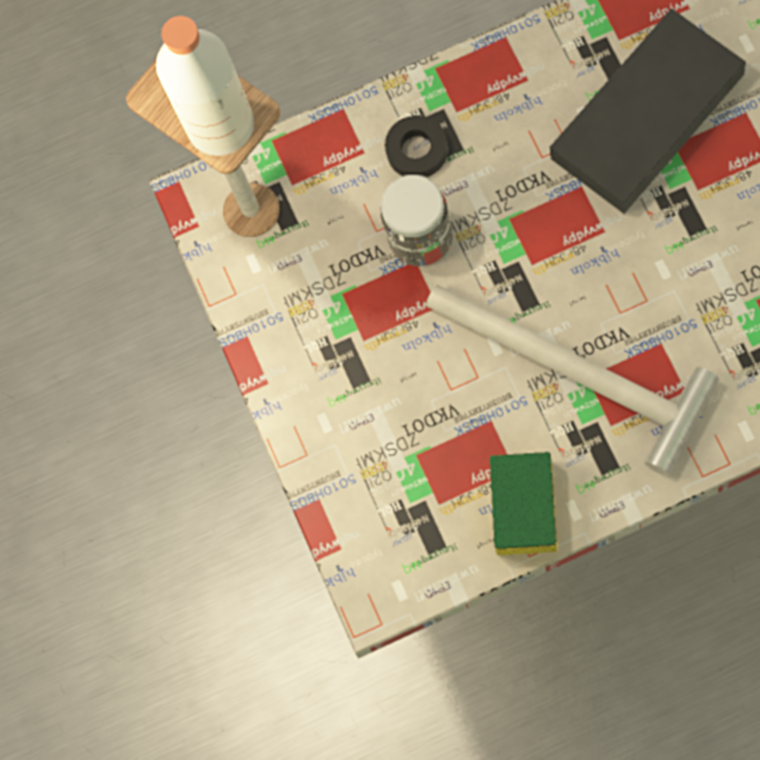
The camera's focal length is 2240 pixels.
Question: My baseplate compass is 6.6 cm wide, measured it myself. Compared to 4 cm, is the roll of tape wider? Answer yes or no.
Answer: Yes.

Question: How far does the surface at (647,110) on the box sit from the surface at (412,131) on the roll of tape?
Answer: I'd say 24 cm.

